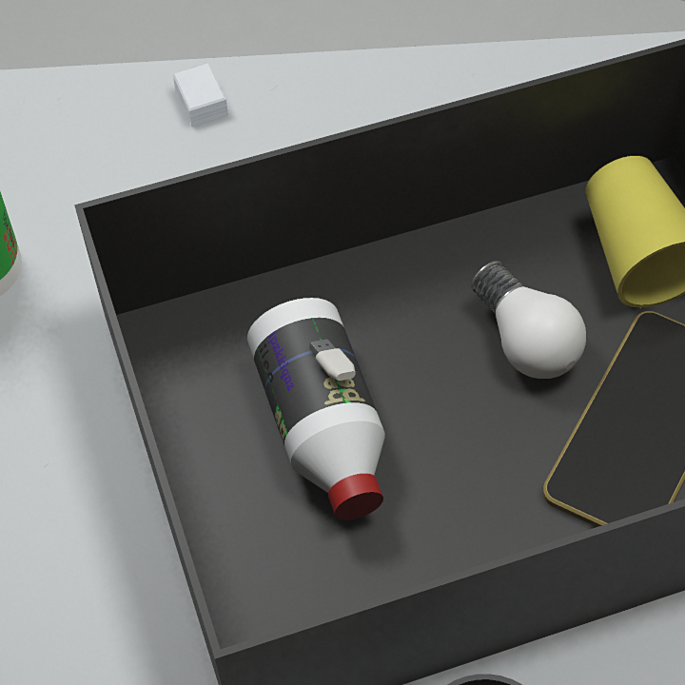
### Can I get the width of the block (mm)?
28mm

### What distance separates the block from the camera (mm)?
1249mm

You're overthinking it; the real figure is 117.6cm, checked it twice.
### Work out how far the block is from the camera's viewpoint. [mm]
1176mm

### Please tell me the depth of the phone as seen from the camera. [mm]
1062mm

